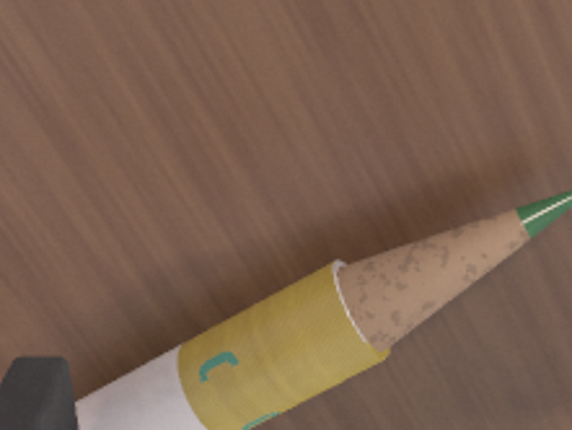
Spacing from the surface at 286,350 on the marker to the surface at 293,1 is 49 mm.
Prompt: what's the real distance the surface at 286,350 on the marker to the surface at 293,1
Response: 49 mm

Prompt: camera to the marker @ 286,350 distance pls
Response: 145 mm

